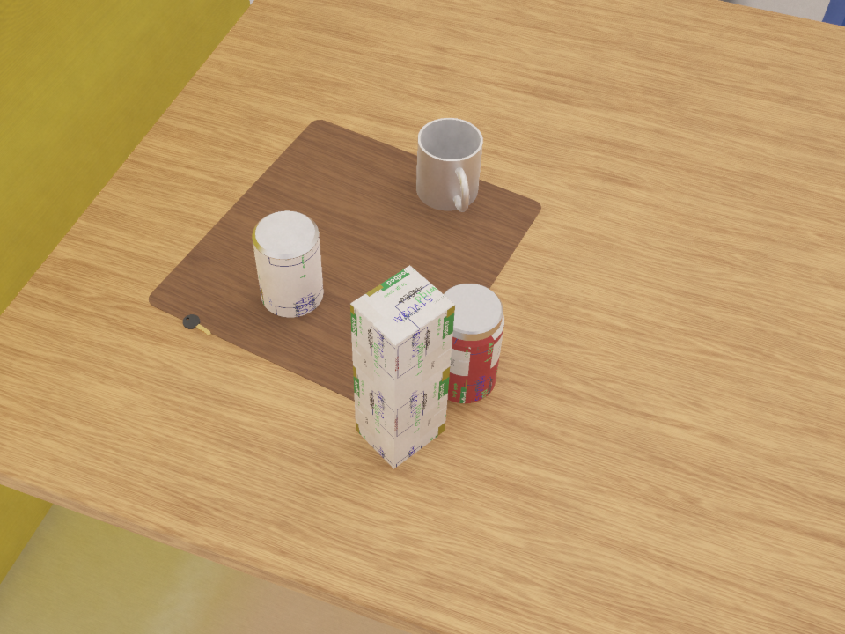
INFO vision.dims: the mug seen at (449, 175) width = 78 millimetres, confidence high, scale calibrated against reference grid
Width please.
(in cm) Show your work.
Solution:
Real size ≈ 7.8 cm, as given
Answer: 7.8 cm
